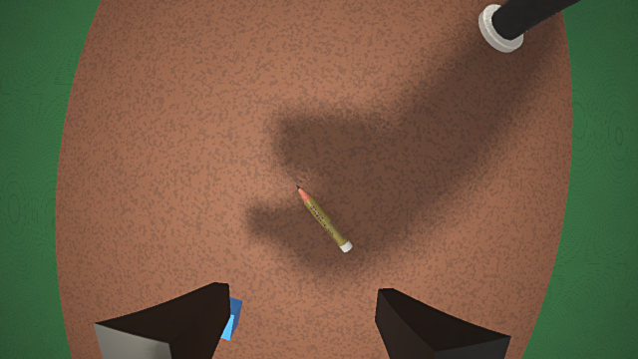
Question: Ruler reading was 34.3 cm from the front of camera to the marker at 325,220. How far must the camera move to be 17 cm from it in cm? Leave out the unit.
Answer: 17.3

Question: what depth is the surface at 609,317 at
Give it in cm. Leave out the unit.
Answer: 116.6

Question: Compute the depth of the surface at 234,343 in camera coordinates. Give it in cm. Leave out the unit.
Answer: 35.9

